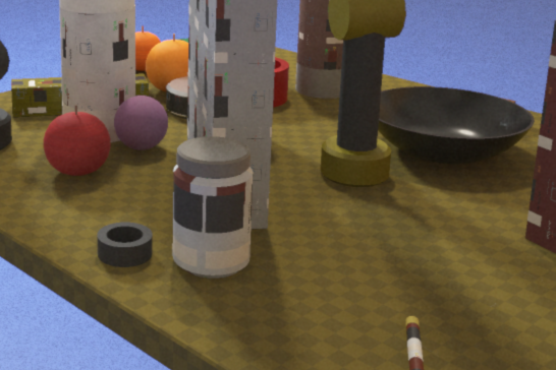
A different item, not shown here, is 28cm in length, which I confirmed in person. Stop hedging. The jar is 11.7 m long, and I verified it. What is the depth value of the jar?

Around 71.7cm.

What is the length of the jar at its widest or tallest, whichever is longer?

Roughly 11.7cm. The 11.7 m figure must have the wrong number or unit.

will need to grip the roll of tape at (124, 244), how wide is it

Around 4.6cm.

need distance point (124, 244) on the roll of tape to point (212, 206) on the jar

Around 9.1cm.

